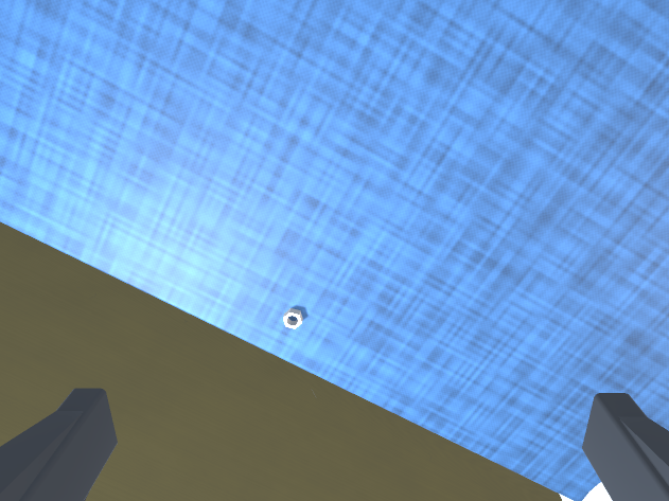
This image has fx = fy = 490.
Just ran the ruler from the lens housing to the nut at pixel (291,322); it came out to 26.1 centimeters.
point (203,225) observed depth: 24.5 centimeters
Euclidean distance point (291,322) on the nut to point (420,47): 14.9 centimeters
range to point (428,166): 22.9 centimeters
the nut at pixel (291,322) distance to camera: 26.1 centimeters
